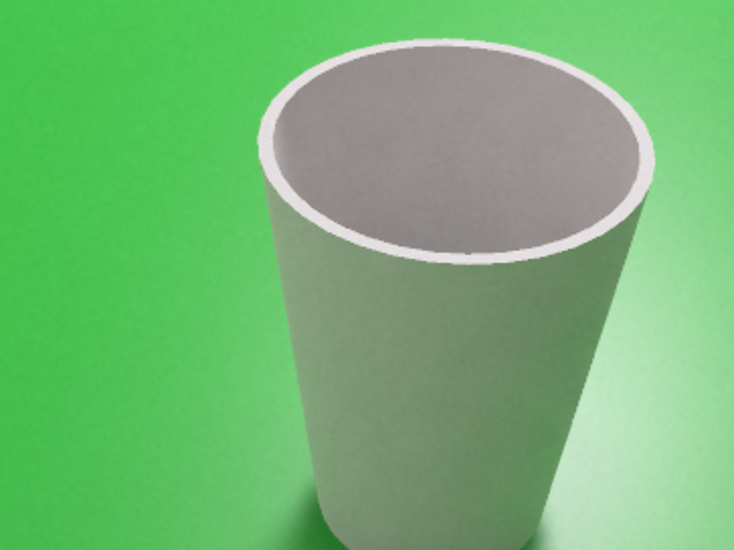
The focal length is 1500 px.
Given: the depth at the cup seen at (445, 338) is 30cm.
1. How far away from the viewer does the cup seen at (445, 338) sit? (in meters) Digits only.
0.3
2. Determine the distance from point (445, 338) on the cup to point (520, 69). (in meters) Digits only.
0.078
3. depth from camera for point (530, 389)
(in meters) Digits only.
0.317
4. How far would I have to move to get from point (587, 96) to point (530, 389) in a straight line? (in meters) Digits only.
0.069
